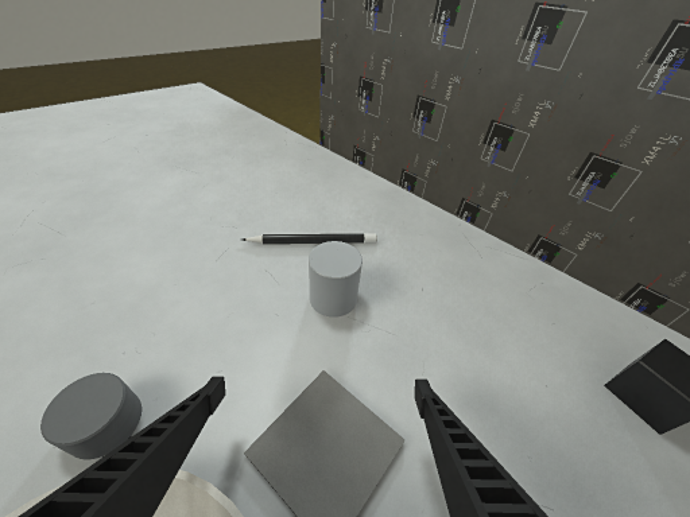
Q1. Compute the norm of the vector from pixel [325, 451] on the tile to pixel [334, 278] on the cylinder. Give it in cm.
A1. Just about 9.8 centimeters.

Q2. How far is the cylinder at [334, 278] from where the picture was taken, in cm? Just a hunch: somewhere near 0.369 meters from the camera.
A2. The cylinder at [334, 278] sits about 20.6 centimeters away.

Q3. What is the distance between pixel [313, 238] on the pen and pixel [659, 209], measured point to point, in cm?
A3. It comes to 53.7 centimeters.

